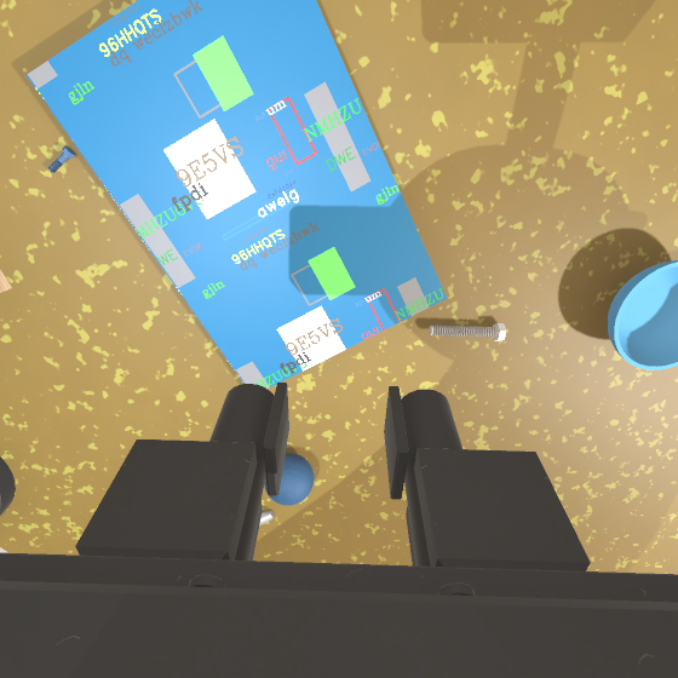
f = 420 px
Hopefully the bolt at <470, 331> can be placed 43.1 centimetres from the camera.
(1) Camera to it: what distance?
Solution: It's roughly 31 centimetres from the lens.
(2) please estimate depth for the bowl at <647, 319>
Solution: Depth: 32.1 centimetres.
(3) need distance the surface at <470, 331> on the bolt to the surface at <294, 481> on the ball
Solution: About 17.2 centimetres, straight-line.
